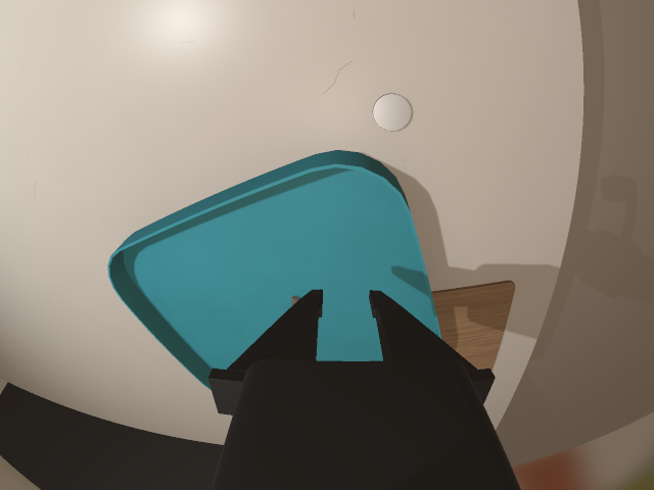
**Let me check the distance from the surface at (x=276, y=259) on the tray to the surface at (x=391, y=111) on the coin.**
approximately 135 millimetres

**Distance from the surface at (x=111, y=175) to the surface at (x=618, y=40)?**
approximately 1516 millimetres

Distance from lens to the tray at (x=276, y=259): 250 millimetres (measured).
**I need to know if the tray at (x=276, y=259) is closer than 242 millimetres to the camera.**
no

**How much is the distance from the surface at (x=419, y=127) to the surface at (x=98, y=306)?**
approximately 404 millimetres

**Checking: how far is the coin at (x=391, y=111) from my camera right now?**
approximately 183 millimetres

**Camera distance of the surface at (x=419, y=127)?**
approximately 189 millimetres

